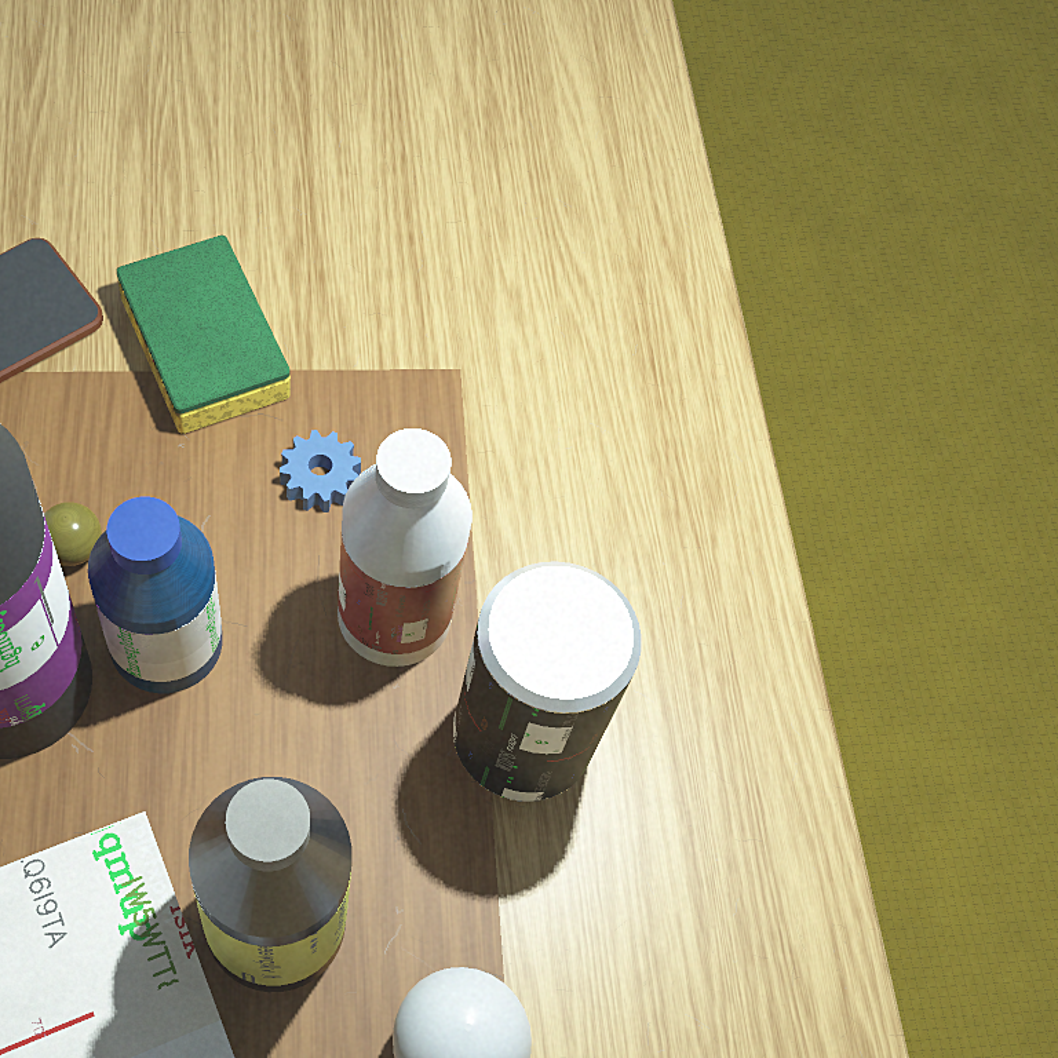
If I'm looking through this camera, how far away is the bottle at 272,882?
55 cm

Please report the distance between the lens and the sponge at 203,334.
78.3 cm

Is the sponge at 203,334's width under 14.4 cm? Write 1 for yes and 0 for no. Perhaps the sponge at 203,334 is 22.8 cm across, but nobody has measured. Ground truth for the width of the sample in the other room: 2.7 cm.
1

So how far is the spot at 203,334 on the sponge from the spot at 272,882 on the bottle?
32.9 cm

